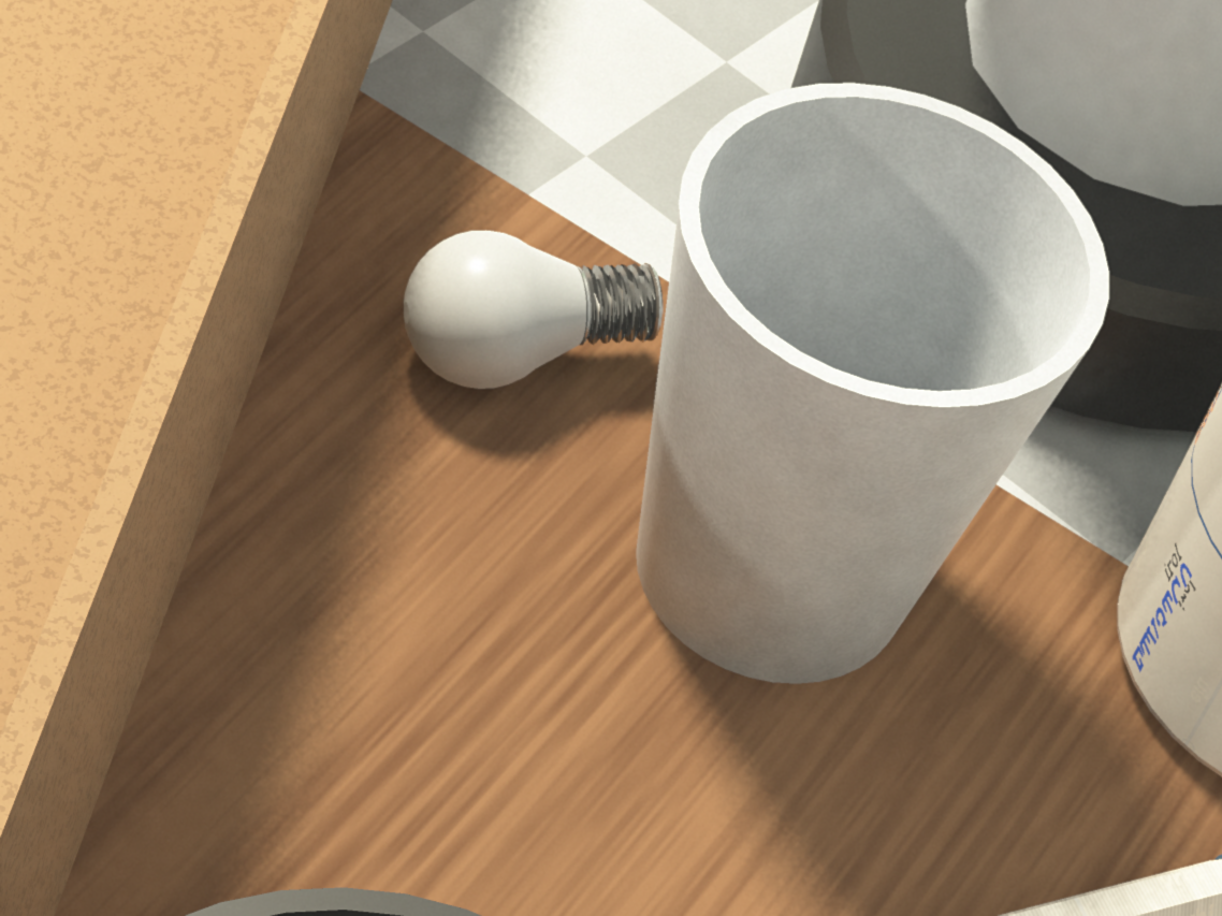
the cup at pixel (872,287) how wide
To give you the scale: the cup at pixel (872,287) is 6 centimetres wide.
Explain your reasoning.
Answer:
Actual span = 6.0 cm (your figure)
No estimate is needed, so the answer is 6.0 cm.
